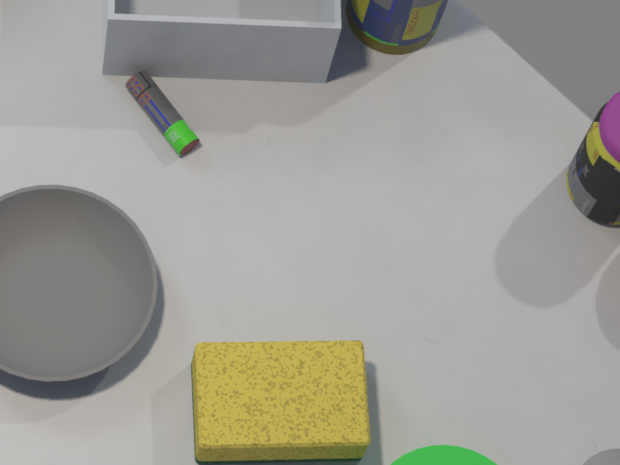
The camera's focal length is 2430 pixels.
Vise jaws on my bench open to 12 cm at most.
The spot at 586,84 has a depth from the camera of 258 cm.
